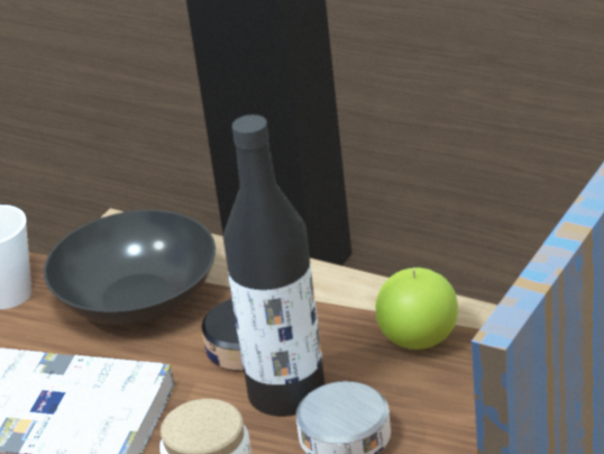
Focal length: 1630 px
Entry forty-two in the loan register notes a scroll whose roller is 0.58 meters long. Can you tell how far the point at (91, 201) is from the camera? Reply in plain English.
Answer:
The camera is 3.58 meters from the point at (91, 201).
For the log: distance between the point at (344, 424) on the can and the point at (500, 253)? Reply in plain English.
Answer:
They're about 1.83 meters apart.
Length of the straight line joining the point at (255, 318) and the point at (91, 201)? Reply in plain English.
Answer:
Around 2.15 meters.
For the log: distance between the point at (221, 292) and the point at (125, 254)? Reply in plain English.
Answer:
That's roughly 0.13 meters.
